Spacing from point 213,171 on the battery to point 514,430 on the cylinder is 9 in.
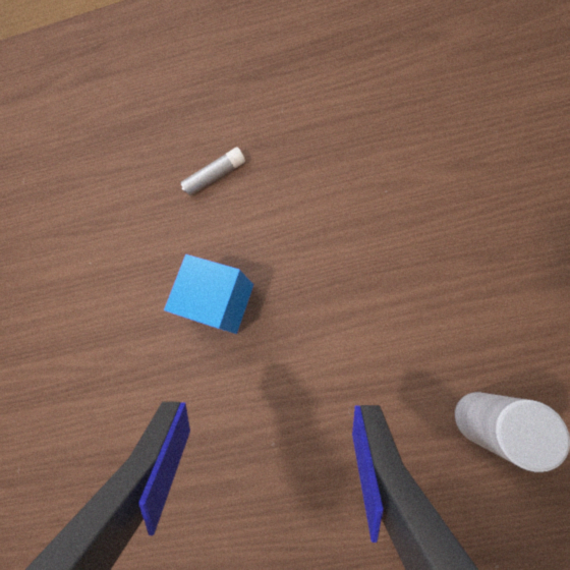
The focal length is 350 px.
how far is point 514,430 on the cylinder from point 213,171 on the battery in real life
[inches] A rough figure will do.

9 in.

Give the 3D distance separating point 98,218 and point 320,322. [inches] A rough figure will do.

Around 7 in.

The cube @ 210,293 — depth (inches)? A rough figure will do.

Around 8 in.

